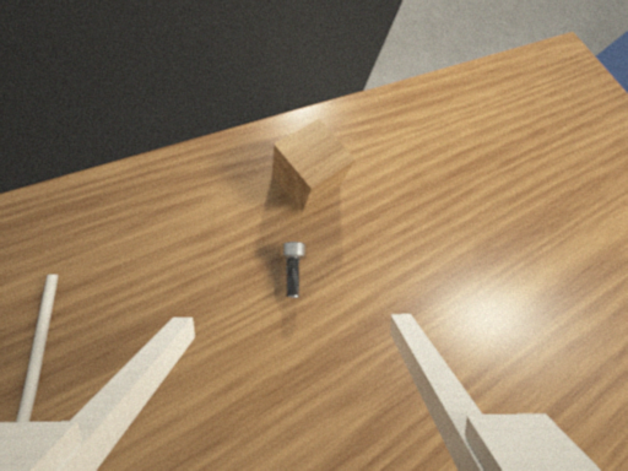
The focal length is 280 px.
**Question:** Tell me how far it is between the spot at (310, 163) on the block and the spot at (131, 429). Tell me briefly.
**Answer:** roughly 22.3 centimeters

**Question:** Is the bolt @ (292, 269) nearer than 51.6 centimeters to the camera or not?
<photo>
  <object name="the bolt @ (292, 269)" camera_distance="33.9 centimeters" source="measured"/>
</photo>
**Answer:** yep

